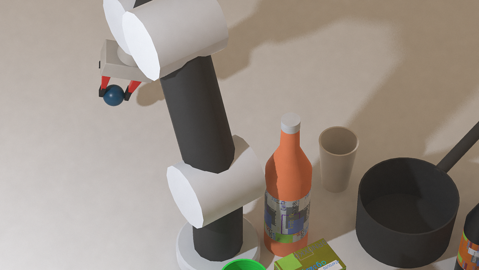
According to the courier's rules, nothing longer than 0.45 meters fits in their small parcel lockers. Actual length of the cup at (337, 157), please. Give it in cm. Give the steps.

Depth ≈ 197.7 cm
Edges: (339, 126), (339, 192)
Apparent span = 192 - 126 = 66 px
Focal length ≈ 1110 px
Real span = depth × apparent span / focal length = 197.7 × 66 / 1110 = 11.8 cm
